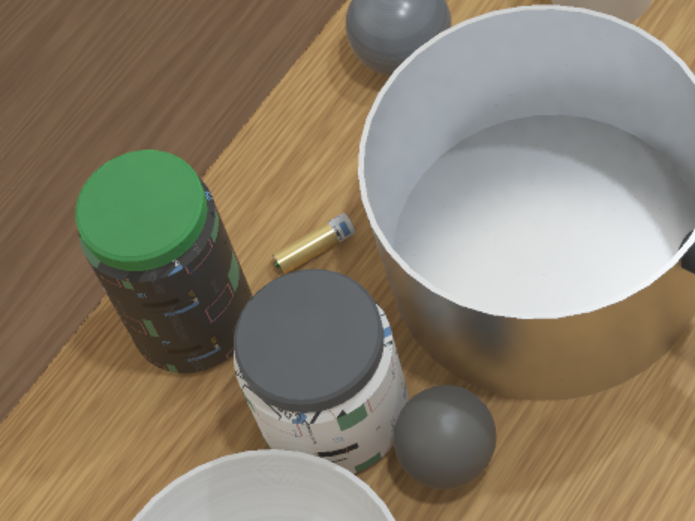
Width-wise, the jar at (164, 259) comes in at 0.07 m.
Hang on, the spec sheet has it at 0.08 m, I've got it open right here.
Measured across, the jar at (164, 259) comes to 0.08 m.
